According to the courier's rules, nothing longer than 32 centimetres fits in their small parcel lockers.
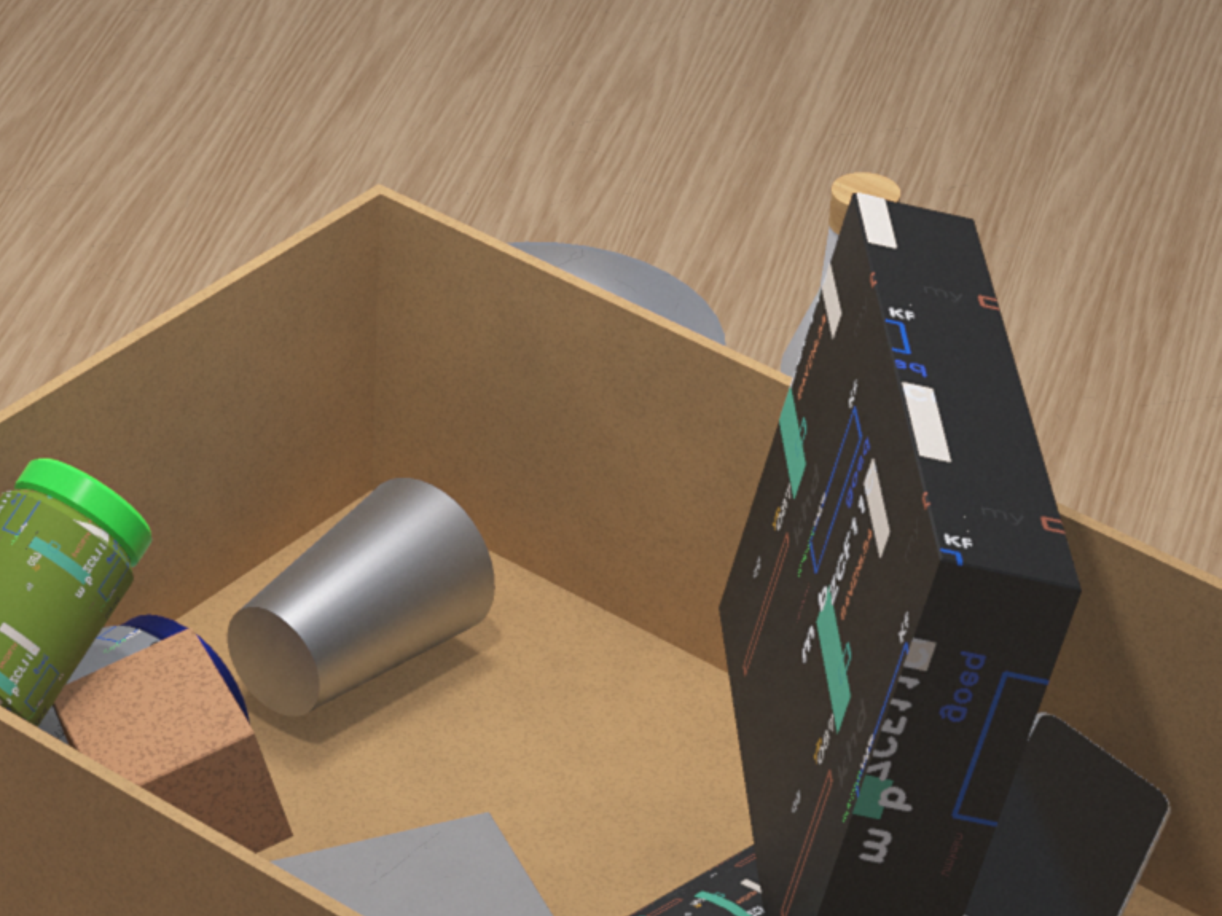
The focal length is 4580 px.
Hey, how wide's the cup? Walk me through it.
Depth ≈ 203.8 cm
Edges: (323, 535), (392, 668)
Size in the image = √((392 − 323)² + (668 − 535)²) = 150 px
True size = depth × size in the image / focal length = 203.8 × 150 / 4580 = 6.7 cm
